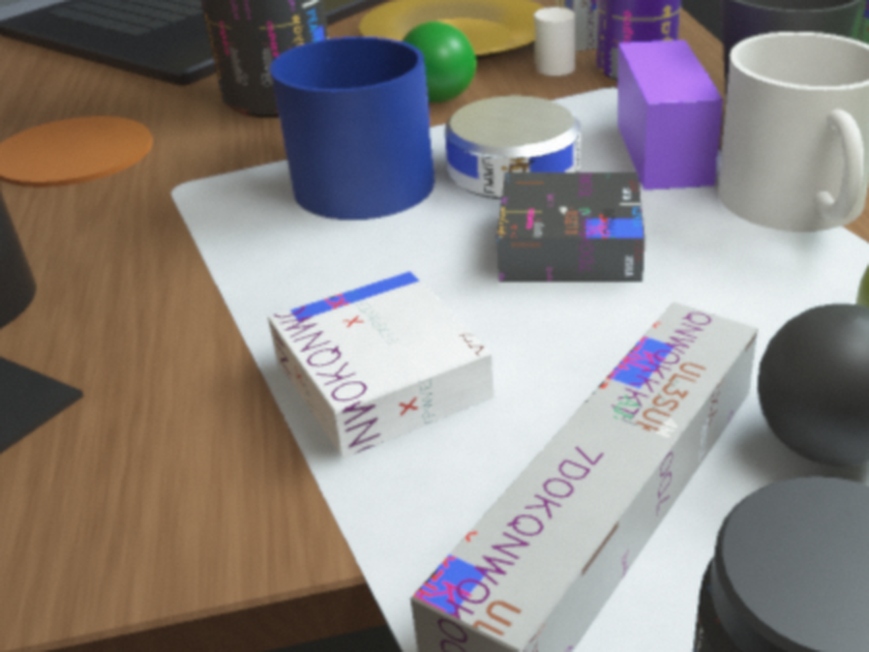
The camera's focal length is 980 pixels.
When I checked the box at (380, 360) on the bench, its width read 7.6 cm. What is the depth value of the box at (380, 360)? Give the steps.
Actual size: about 7.6 cm (from the question)
Endpoints: (298, 390), (461, 324)
Size in the image = sqrt((461 - 298)^2 + (390 - 324)^2) = 176 px
Depth = focal length * actual size / size in the image = 980 * 7.6 / 176 = 42.3 cm
